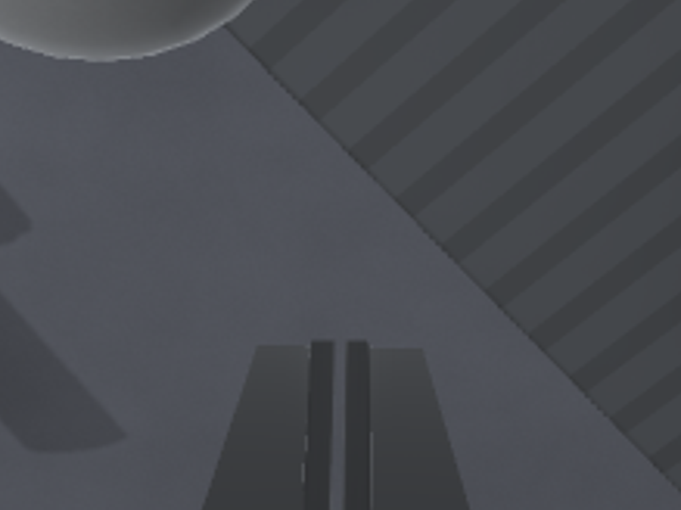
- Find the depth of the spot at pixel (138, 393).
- 30.8 centimetres
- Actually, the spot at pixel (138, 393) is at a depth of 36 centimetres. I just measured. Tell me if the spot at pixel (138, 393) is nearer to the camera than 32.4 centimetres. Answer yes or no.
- no
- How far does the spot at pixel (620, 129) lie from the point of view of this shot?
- 32.9 centimetres
